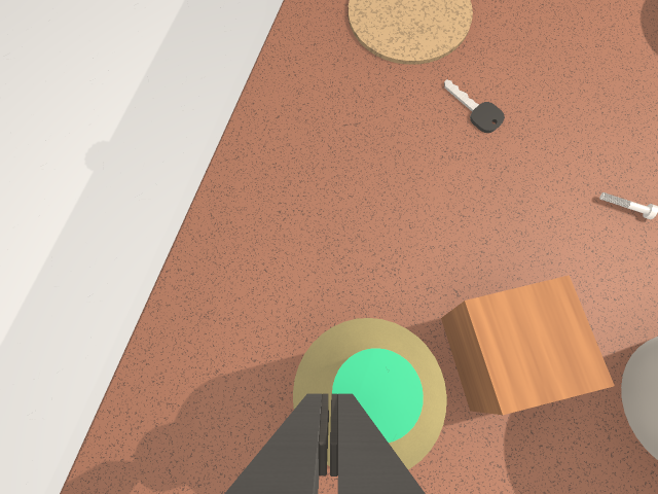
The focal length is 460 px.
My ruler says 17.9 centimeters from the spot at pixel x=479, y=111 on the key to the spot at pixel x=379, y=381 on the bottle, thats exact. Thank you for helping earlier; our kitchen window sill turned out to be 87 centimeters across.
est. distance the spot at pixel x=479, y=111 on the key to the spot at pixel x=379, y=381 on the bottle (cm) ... 17.9
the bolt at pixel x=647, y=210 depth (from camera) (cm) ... 22.3
